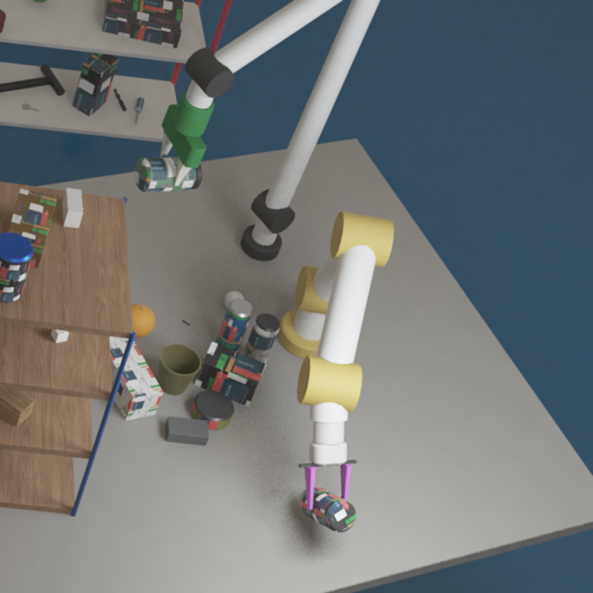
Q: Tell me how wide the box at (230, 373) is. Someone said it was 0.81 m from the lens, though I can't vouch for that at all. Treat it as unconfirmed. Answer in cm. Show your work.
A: Depth: about 472.6 cm
Edge pixels: (202, 362), (257, 385)
Span in pixels = sqrt((257 - 202)^2 + (385 - 362)^2) = 60 px
Focal length: about 2280 px
Real span = depth * span in pixels / focal length = 472.6 * 60 / 2280 = 12.4 cm
